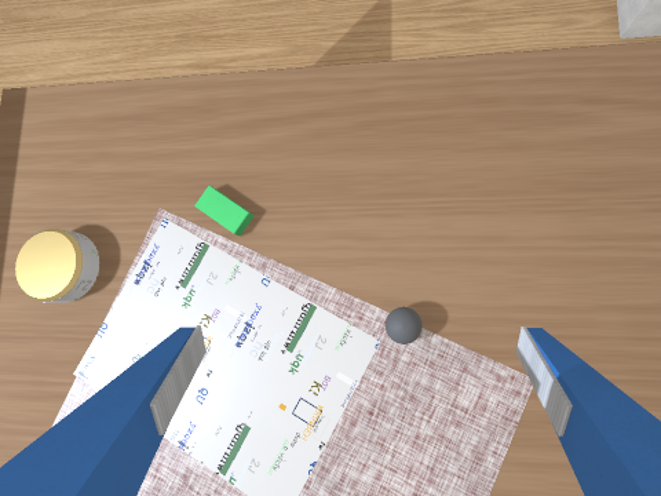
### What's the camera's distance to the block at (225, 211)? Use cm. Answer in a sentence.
The depth at the block at (225, 211) is 47.7 cm.

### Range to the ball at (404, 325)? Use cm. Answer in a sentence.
Relative to the camera, the ball at (404, 325) sits at a depth of 39.8 cm.

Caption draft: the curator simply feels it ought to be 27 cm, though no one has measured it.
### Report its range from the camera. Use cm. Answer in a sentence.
The camera is separated from the ball at (404, 325) by 39.8 cm.

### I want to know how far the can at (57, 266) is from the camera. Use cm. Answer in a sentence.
The camera sees the can at (57, 266) at a depth of 49 cm.

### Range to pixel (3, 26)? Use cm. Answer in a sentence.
The camera sees pixel (3, 26) at a depth of 154.3 cm.

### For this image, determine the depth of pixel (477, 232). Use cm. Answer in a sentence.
The range from the camera to pixel (477, 232) is 43.3 cm.

